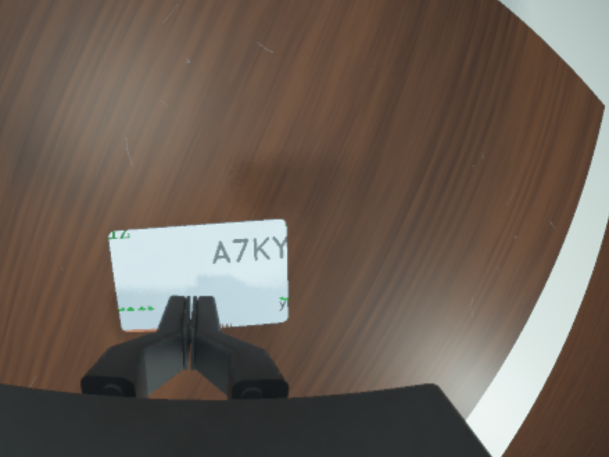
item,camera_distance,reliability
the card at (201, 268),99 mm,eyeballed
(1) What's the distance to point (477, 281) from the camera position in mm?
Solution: It's 231 mm away.
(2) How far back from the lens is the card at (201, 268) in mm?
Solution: That's 189 mm.
